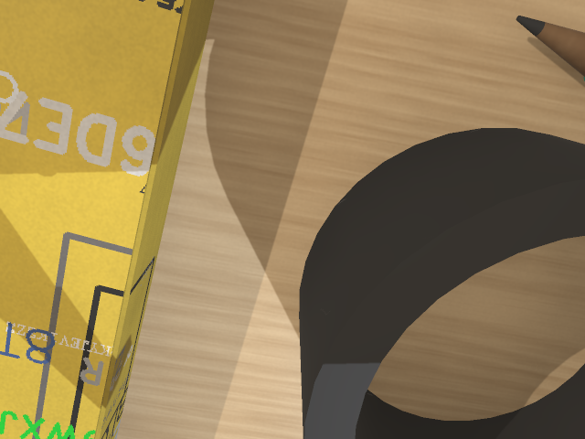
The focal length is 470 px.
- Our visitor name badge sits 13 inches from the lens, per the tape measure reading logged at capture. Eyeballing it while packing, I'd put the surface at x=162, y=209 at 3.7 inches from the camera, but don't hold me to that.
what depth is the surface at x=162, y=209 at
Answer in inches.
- It's about 4.3 inches away.
